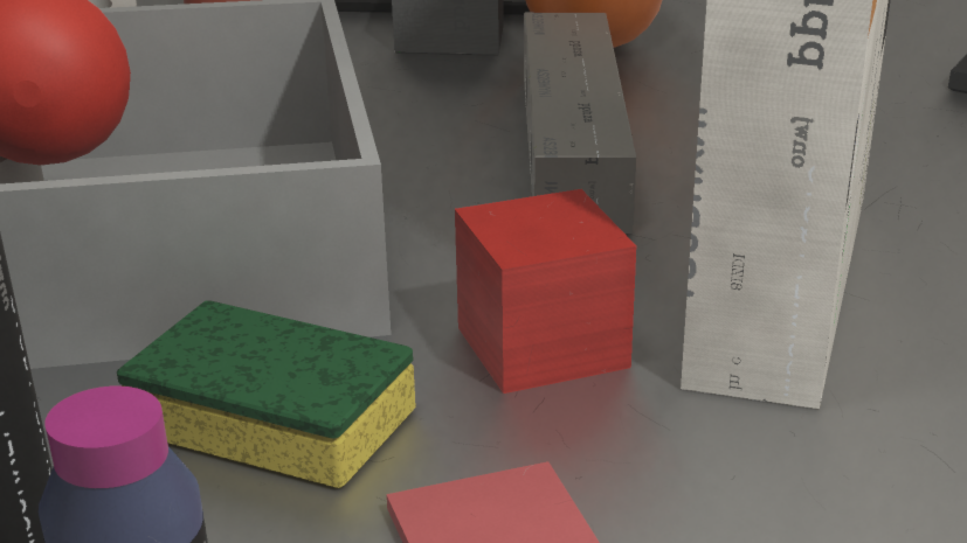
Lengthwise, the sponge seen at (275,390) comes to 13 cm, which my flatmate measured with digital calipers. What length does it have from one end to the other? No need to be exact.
13 cm
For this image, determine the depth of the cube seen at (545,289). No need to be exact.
74 cm
